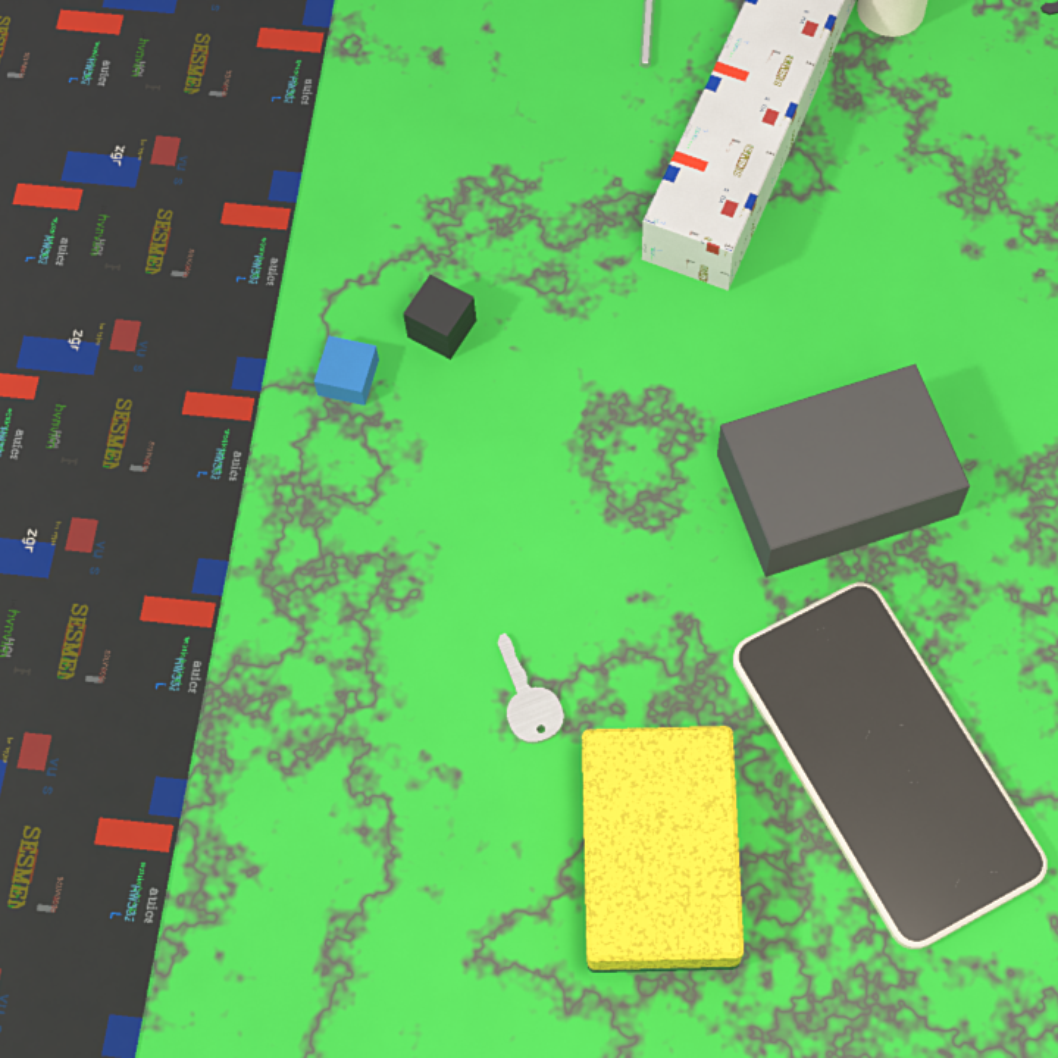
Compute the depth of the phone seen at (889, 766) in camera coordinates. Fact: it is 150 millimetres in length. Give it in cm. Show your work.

Real size ≈ 15.0 cm, as given
Edge pixels: (799, 610), (981, 916)
Size in pixels = sqrt((981 - 799)^2 + (916 - 610)^2) = 356 px
Focal length ≈ 2100 px
Depth = focal length * real size / size in pixels = 2100 * 15.0 / 356 = 88.5 cm
